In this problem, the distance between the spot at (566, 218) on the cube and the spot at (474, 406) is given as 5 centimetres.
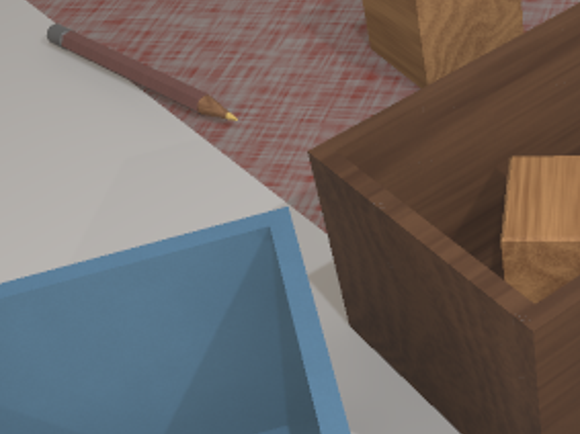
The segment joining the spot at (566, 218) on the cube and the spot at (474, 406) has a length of 5 centimetres.
